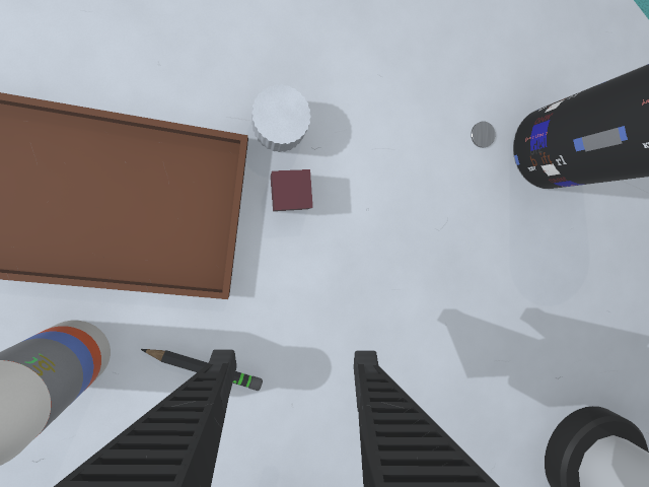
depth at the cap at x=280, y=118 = 23.8 centimetres
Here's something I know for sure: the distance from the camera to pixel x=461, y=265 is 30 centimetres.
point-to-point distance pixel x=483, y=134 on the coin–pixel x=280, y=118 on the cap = 16.7 centimetres
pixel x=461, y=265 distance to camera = 30 centimetres
